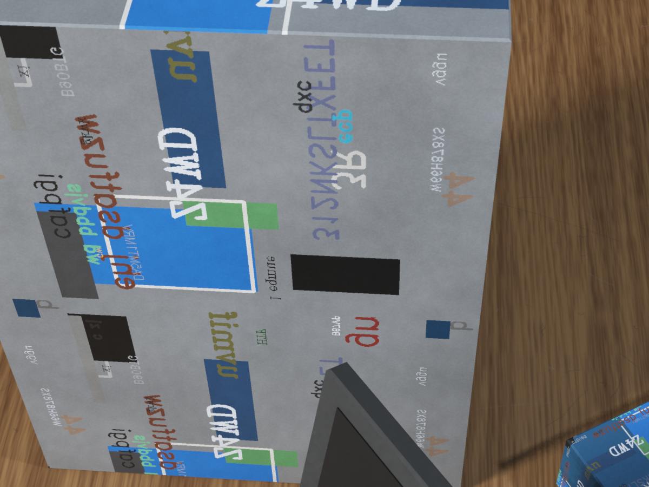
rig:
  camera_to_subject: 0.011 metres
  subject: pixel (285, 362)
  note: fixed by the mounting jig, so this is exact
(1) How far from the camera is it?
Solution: That 0.011 metres doesn't fit this picture. I'd estimate 0.496 metres.
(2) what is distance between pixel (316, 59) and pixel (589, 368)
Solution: 0.297 metres
